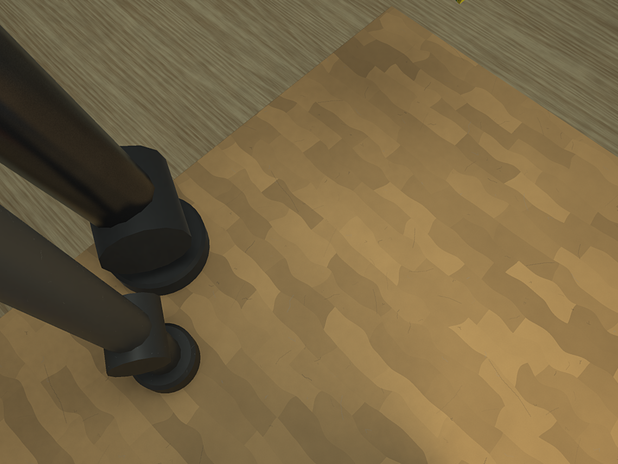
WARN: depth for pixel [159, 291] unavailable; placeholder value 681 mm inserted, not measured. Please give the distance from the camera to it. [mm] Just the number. 556
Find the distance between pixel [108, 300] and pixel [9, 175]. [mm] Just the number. 1305
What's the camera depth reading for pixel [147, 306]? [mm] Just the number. 421
